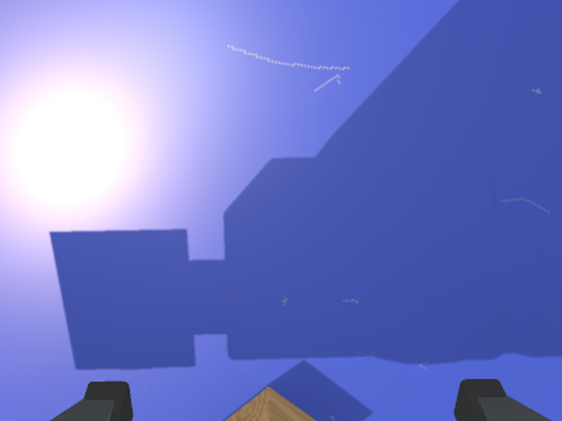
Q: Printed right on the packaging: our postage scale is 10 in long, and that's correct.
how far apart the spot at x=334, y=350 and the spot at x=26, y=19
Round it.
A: 4 in
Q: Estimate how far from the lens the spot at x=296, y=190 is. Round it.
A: 6 in
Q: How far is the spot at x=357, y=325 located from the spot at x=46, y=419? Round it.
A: 4 in
